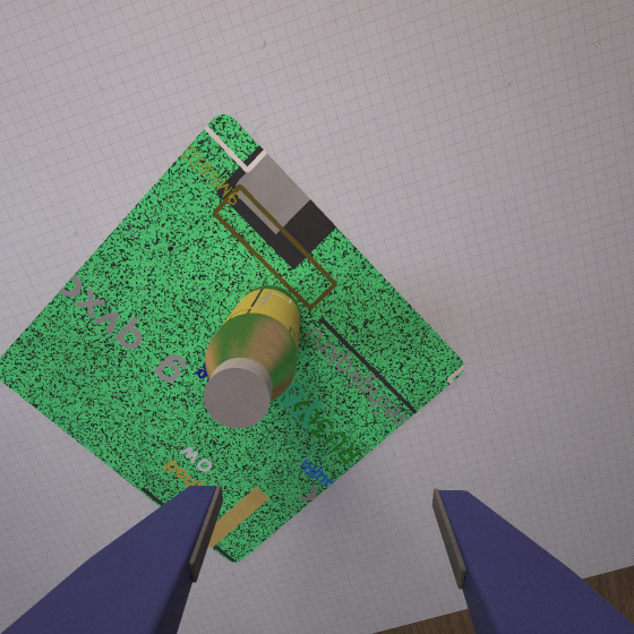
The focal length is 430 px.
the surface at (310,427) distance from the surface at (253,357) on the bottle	0.171 meters
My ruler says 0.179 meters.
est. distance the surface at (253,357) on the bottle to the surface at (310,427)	0.179 meters
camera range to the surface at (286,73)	0.307 meters
